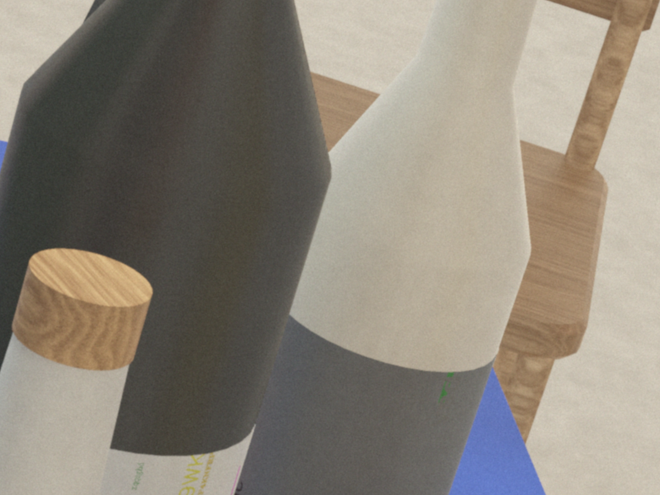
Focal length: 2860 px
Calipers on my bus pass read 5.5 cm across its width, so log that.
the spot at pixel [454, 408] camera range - 91 cm.
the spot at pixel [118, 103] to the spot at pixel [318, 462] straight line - 19.7 cm.
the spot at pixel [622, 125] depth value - 421.8 cm.
